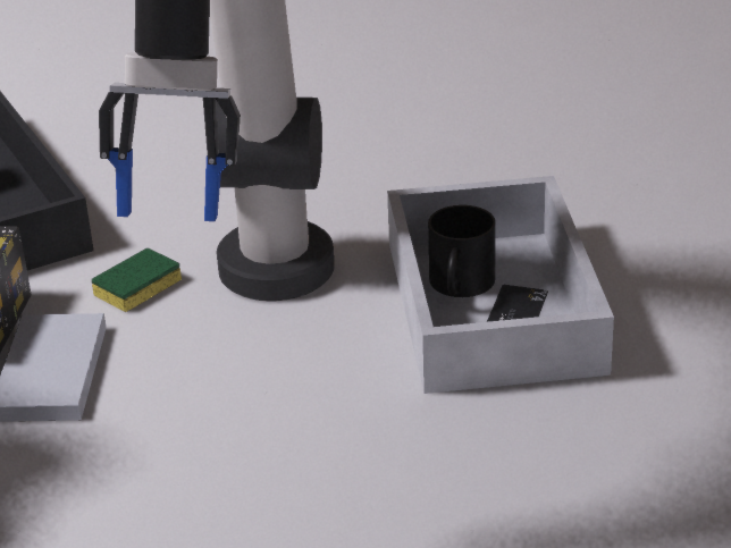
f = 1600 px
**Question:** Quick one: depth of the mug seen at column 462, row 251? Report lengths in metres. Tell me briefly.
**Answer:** Around 1.79 metres.

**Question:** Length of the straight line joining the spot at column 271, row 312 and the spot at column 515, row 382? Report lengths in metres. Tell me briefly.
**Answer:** About 0.3 metres, straight-line.

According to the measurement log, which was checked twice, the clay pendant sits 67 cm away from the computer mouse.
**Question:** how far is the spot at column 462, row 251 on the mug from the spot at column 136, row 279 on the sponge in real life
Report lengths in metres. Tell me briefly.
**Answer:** ~0.38 metres

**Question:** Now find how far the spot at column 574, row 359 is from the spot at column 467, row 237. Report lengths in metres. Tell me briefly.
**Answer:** Somewhere around 0.25 metres.

